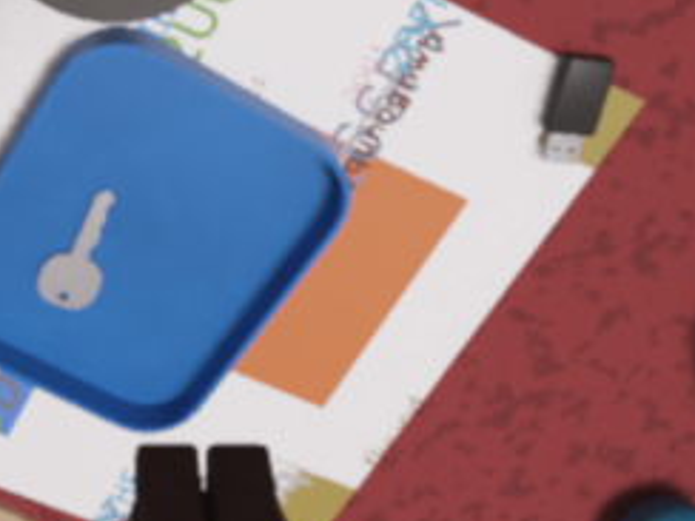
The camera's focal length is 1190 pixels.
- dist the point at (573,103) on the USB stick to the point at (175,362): 175 millimeters
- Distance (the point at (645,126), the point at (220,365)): 177 millimeters
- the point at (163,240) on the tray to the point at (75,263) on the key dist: 34 millimeters
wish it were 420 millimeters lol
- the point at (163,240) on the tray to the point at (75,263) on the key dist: 34 millimeters
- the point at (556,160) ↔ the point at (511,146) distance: 16 millimeters
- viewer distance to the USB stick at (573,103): 429 millimeters
